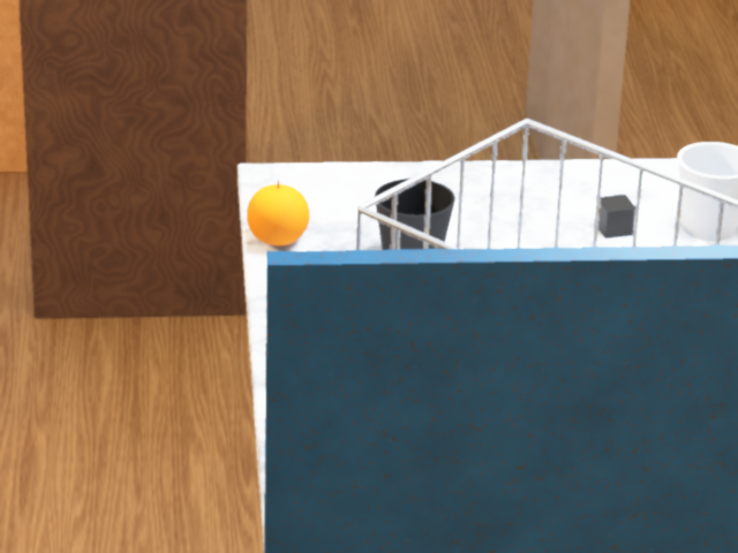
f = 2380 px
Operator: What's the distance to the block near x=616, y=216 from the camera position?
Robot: About 2.56 meters
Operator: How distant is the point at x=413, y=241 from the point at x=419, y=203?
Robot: About 0.07 meters
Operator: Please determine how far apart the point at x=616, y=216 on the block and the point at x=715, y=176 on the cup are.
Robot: About 0.11 meters
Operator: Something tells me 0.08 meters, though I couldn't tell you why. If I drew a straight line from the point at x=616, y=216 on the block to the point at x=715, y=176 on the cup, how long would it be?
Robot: About 0.11 meters
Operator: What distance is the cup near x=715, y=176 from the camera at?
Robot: About 2.52 meters
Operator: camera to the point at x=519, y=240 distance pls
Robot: About 2.42 meters
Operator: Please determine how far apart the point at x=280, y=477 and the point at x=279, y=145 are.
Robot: About 3.01 meters
